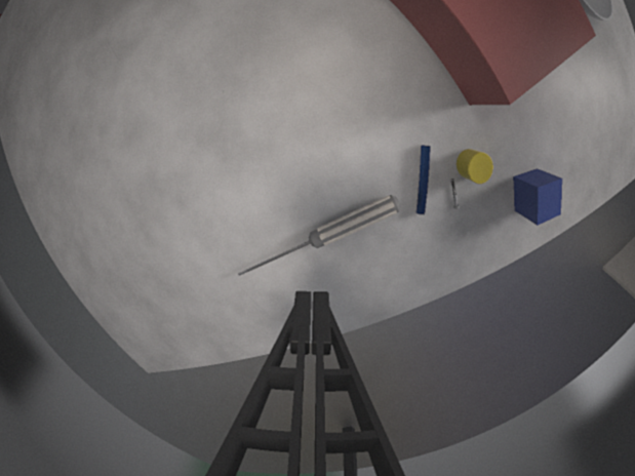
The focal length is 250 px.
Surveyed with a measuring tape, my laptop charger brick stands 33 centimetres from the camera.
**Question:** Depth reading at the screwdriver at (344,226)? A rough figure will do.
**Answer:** about 19 centimetres

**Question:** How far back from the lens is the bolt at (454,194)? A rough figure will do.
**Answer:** about 19 centimetres

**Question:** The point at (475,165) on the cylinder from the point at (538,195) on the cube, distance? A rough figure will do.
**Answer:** about 7 centimetres

